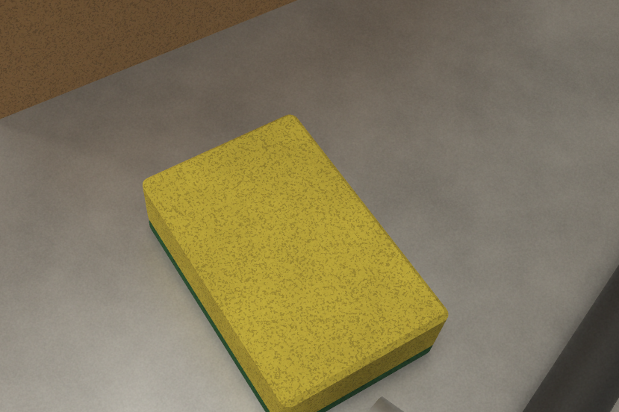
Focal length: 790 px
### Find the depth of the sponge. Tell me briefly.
That's 0.288 m.

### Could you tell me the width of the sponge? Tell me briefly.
My estimate is 0.074 m.

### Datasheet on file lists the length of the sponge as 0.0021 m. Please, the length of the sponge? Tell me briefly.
It looks closer to 0.11 m, so I'd double-check that 0.0021 m.

